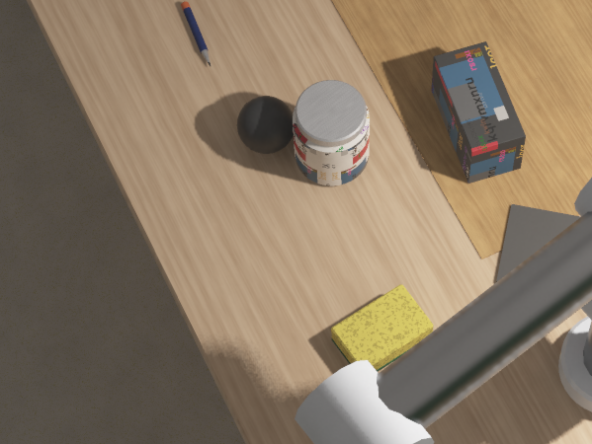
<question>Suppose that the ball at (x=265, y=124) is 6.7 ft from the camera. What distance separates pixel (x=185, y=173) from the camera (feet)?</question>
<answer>6.8 ft.</answer>
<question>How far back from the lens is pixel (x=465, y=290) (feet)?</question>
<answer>6.6 ft.</answer>
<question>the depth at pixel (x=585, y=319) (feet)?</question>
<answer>6.4 ft.</answer>
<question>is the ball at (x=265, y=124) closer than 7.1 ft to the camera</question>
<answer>Yep.</answer>
